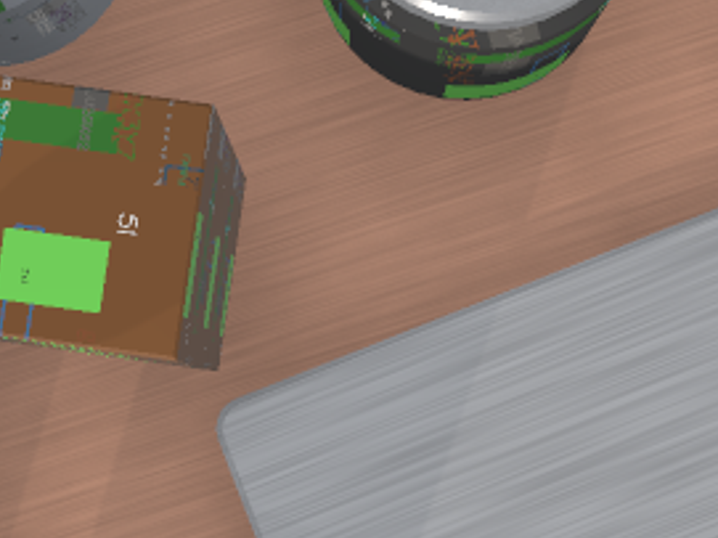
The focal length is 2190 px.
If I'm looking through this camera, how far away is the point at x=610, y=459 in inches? 24.7 in
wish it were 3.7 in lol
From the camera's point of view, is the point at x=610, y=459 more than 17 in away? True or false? true
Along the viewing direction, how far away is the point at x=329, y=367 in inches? 24.8 in
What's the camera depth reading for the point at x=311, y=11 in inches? 25.5 in
